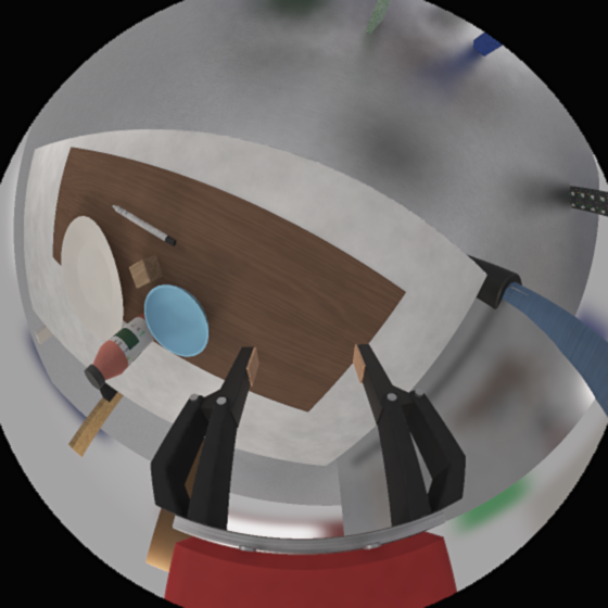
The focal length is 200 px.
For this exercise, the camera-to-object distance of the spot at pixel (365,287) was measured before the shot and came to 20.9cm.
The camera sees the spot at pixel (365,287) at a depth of 20.9cm.
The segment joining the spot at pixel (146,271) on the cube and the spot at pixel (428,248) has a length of 31.2cm.
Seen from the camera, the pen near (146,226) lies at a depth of 17.1cm.
